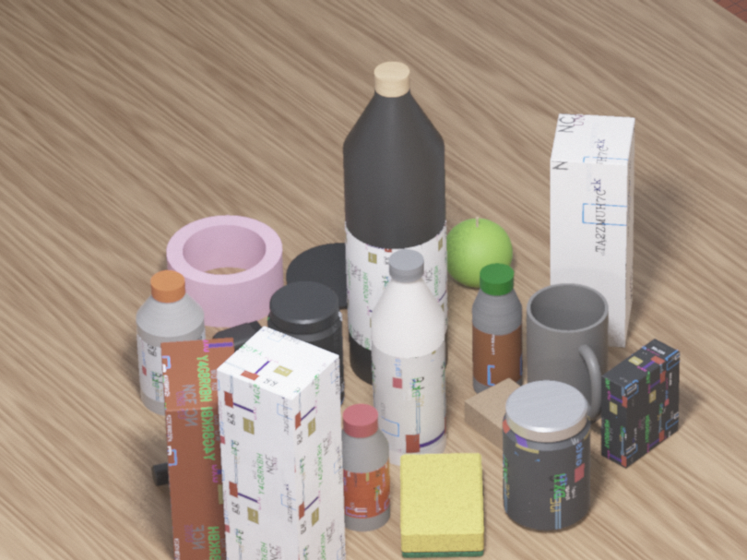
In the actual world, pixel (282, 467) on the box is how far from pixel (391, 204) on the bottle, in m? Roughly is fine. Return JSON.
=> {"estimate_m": 0.3}
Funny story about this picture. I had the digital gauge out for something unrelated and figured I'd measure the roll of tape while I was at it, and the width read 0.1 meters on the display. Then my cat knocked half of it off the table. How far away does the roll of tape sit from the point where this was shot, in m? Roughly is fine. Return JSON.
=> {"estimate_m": 4.7}
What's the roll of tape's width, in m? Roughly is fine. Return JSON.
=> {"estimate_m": 0.1}
